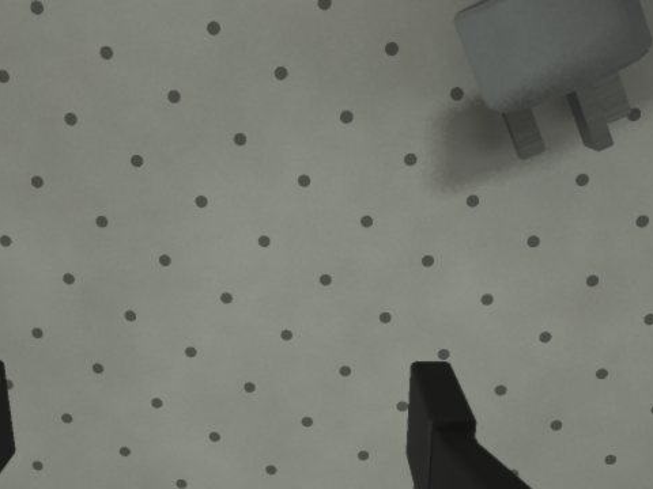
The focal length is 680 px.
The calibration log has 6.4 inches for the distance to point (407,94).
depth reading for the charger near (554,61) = 5.1 inches.
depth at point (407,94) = 6.4 inches.
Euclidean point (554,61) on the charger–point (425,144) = 1.7 inches.
